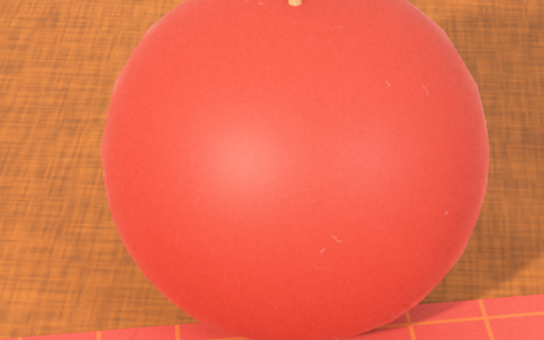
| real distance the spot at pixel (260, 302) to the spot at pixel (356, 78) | 4.6 cm |
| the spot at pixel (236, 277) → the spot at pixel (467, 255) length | 8 cm |
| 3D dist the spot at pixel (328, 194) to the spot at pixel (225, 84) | 2.8 cm |
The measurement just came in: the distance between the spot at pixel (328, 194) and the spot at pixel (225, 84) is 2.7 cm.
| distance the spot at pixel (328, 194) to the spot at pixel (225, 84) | 2.7 cm |
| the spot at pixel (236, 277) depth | 29.3 cm |
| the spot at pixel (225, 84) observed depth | 28.8 cm |
